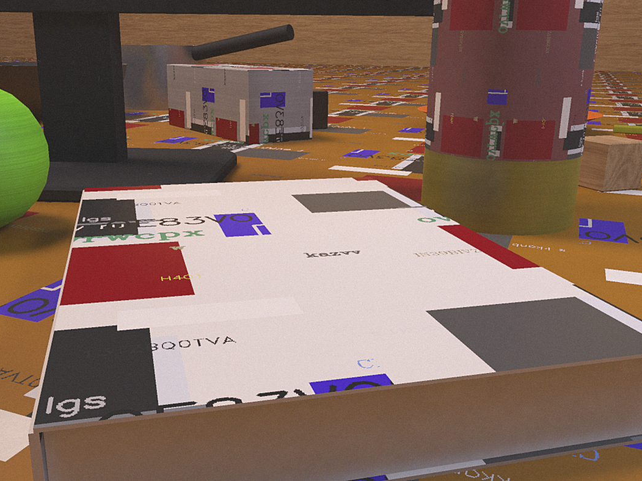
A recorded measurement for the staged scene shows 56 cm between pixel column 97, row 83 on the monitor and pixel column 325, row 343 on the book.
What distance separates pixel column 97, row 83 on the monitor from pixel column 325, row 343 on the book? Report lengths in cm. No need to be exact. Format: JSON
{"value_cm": 56}
